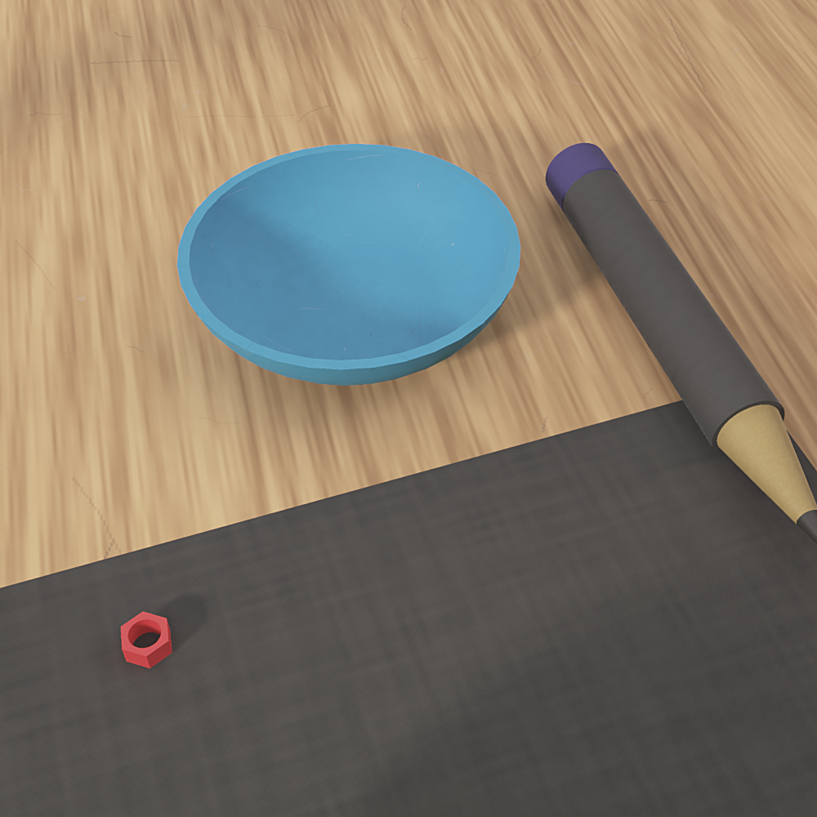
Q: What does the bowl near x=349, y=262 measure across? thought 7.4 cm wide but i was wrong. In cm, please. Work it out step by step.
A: Depth: about 30.6 cm
Edge pixels: (177, 264), (519, 264)
Size in pixels = 519 - 177 = 342 px
Focal length: about 1220 px
True size = depth * size in pixels / focal length = 30.6 * 342 / 1220 = 8.6 cm
